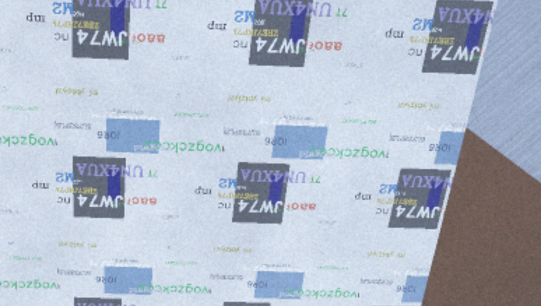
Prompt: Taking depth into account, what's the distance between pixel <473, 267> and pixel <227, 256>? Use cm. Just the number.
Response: 11.6

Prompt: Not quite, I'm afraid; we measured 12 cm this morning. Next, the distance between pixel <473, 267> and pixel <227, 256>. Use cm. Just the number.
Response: 12

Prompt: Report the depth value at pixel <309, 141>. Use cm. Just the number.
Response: 25.9

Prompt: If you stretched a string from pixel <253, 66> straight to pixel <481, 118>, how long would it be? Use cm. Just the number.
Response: 10.5

